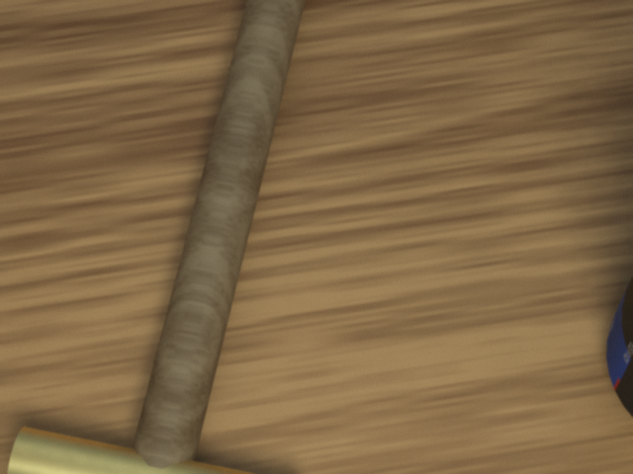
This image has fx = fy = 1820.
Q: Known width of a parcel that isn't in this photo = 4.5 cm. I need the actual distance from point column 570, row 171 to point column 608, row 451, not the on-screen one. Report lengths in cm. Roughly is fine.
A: 12 cm
